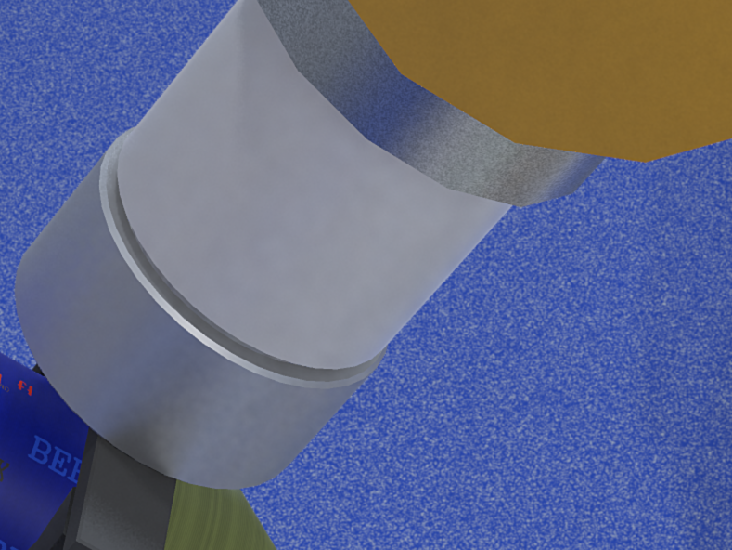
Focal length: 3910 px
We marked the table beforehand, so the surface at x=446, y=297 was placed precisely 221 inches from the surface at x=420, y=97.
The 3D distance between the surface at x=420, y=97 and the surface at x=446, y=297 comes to 221 inches.
